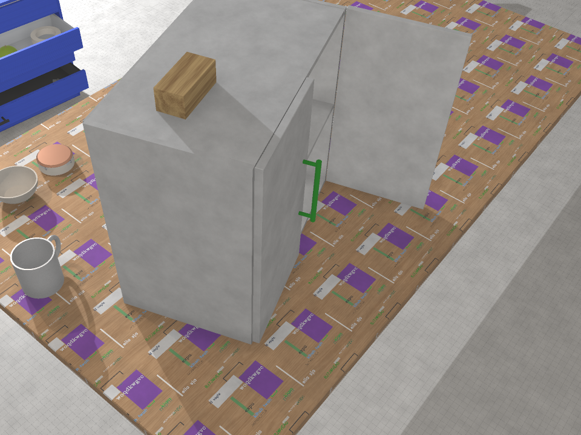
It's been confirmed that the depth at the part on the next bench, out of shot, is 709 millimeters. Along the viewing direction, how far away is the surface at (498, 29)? about 2162 millimeters
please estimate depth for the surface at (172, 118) about 1035 millimeters
